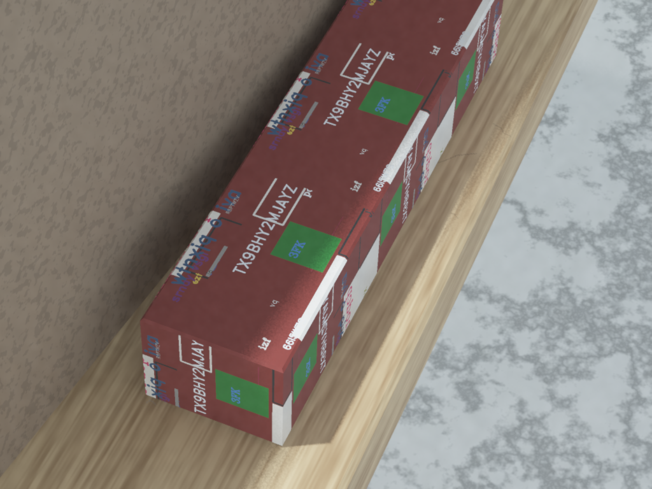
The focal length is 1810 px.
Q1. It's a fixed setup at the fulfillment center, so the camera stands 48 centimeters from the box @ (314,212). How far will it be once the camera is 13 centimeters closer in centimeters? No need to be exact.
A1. 35

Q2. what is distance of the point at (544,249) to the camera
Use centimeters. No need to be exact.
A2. 144

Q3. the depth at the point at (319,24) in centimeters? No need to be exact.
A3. 54

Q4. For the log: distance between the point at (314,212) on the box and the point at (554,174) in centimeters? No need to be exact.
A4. 103

